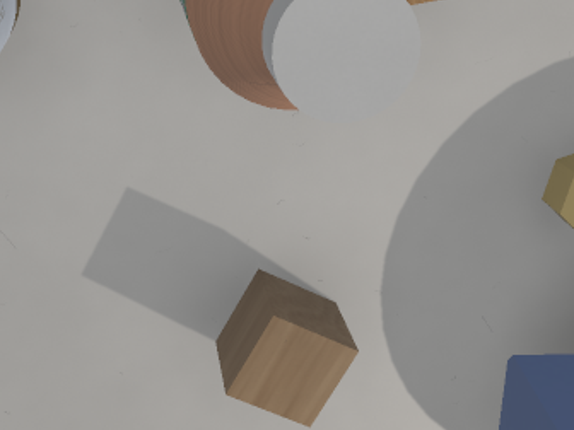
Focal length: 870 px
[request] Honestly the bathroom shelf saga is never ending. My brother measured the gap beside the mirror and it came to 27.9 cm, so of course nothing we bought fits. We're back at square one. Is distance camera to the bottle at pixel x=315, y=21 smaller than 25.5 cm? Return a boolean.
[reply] True
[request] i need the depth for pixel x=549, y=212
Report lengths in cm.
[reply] 38.8 cm
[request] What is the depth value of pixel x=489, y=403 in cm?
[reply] 42.4 cm
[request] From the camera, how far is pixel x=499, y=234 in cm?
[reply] 38.8 cm
